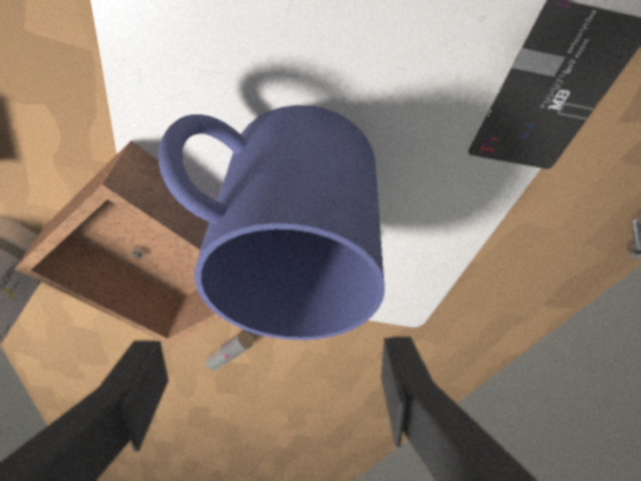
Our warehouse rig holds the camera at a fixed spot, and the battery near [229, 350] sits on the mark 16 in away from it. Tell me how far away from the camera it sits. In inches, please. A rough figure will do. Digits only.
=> 16
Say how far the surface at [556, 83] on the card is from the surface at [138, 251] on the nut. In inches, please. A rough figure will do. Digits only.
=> 12
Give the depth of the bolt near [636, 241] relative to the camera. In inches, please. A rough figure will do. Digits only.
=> 11
